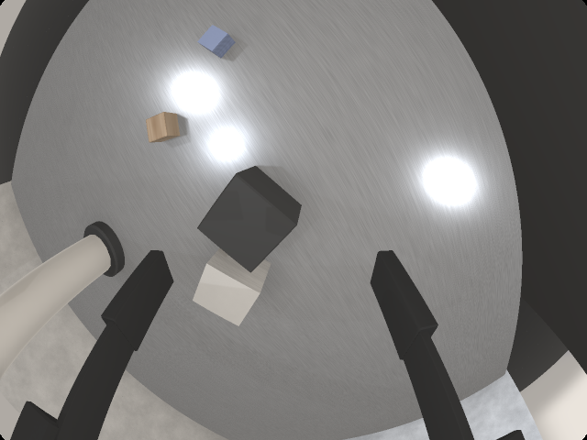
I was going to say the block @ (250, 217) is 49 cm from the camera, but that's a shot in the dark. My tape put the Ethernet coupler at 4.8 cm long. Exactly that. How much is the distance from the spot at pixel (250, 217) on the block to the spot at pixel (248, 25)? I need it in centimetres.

19.6

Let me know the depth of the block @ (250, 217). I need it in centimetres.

16.9

